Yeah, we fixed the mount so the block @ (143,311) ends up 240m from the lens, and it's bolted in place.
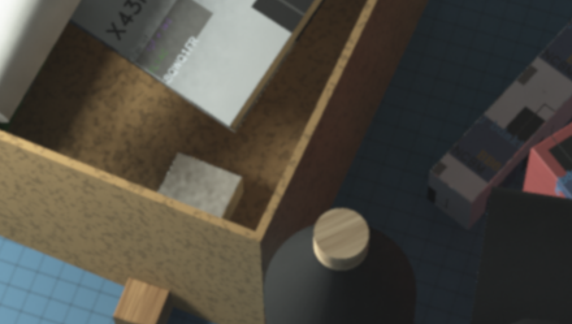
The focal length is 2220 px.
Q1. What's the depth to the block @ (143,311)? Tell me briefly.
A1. 240m can't be right. It looks like about 1.5m.

